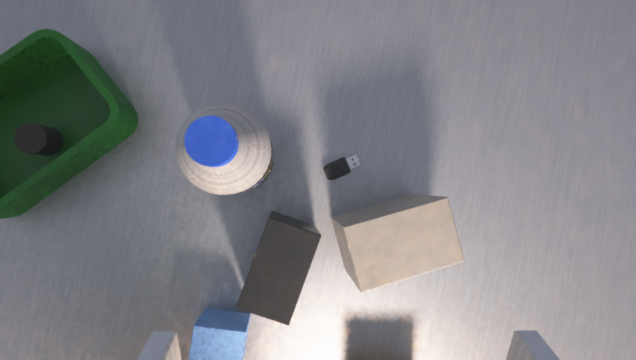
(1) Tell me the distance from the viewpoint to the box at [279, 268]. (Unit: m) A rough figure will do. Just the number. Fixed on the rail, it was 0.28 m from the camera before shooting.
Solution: 0.28
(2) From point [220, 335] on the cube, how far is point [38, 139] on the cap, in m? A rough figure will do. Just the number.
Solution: 0.22
